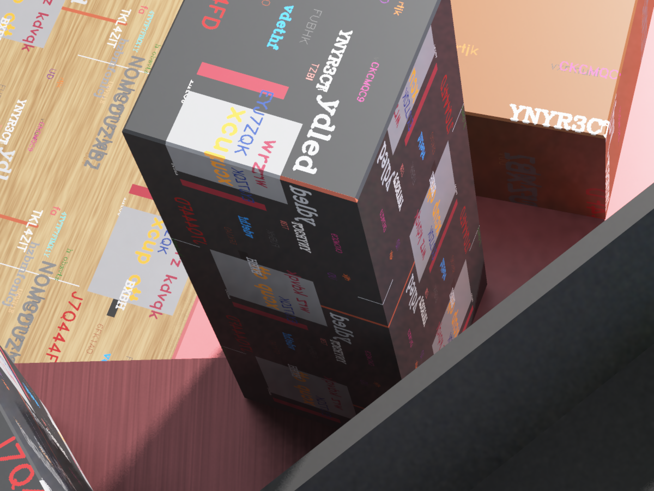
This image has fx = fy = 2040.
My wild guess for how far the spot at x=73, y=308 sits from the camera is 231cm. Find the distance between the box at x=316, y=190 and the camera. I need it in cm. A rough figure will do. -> approx. 53cm
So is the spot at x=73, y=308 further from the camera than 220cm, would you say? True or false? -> false
